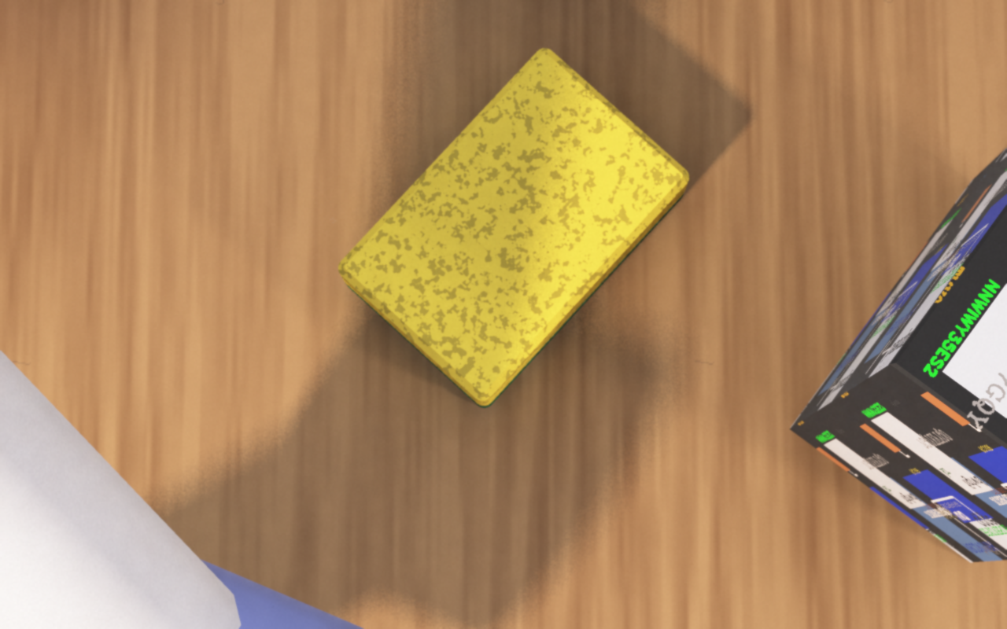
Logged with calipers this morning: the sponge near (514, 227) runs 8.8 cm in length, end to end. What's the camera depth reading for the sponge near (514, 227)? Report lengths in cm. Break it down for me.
Physical size ~ 8.8 cm (as stated)
Opposite edges: (407, 342), (619, 111)
Size in the image = sqrt((619 - 407)**2 + (342 - 111)**2) = 314 px
Focal length ~ 2090 px
Depth = focal length * physical size / size in the image = 2090 * 8.8 / 314 = 58.6 cm
